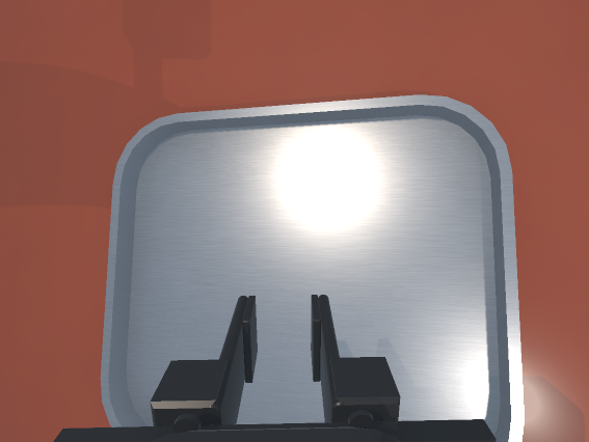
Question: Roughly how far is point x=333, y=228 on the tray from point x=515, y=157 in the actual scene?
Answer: 12.5 centimeters

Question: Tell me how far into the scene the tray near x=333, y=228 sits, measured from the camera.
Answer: 24.1 centimeters

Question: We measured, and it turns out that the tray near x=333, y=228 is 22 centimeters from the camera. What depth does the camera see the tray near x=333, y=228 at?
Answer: 22 centimeters

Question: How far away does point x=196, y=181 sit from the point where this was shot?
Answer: 24.5 centimeters

